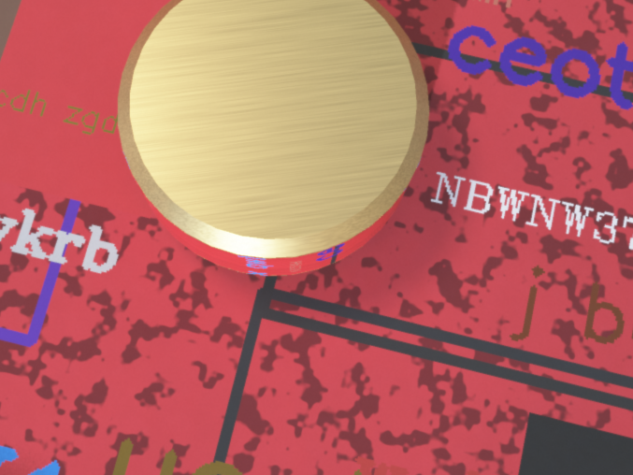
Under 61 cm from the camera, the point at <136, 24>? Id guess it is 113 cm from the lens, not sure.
Yes.
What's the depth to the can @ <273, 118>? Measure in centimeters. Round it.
24 cm.
